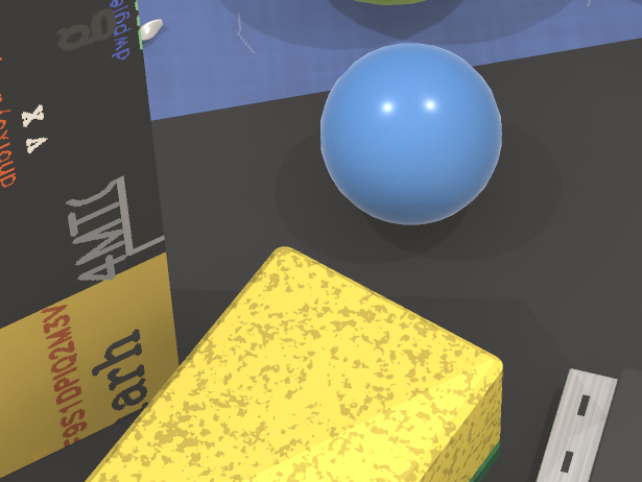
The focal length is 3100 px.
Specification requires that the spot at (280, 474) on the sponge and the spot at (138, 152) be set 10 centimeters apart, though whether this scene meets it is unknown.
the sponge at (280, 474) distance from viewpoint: 66 centimeters.
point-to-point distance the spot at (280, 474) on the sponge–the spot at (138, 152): 8 centimeters.
